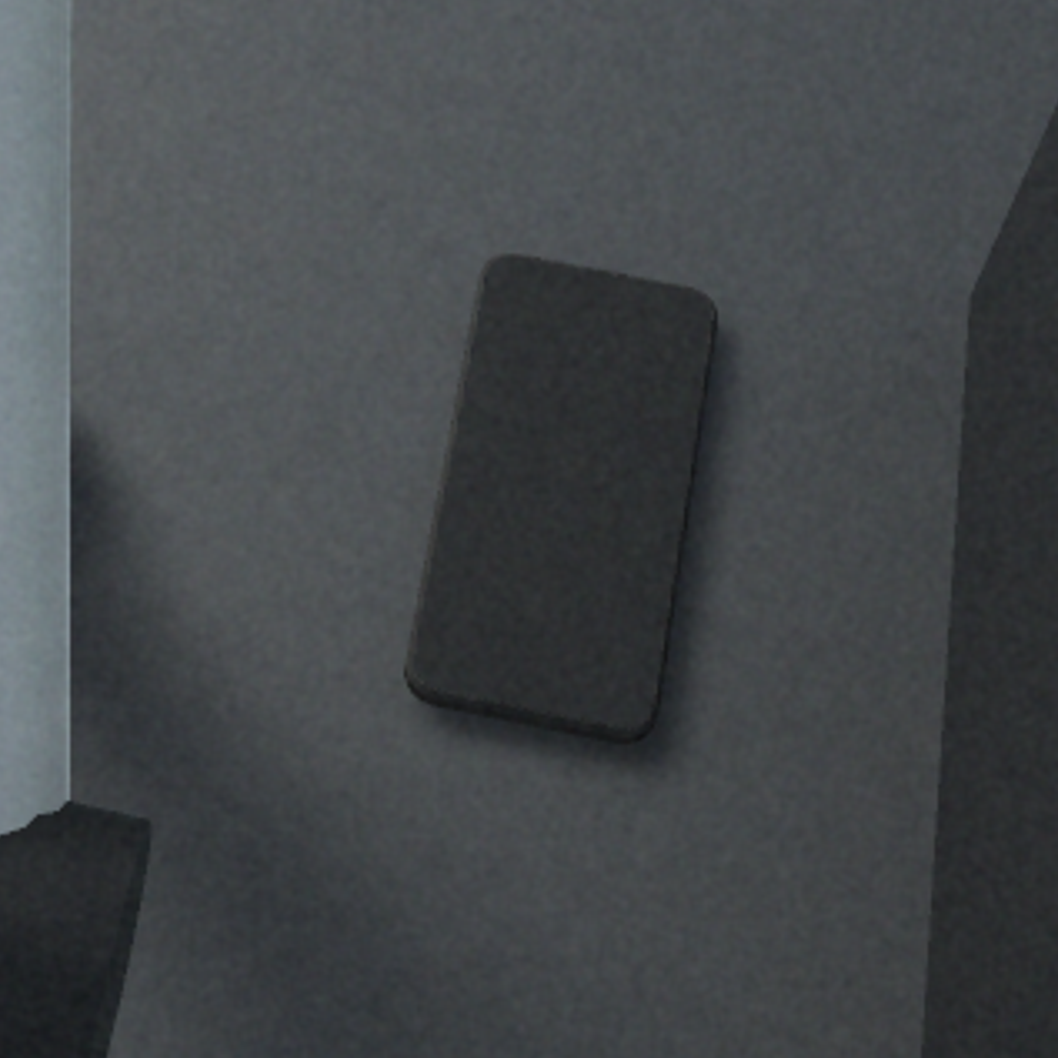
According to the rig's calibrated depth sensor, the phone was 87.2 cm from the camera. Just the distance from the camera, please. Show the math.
Depth: about 87.2 cm (as stated)
There's nothing to calculate: the depth is 87.2 cm.
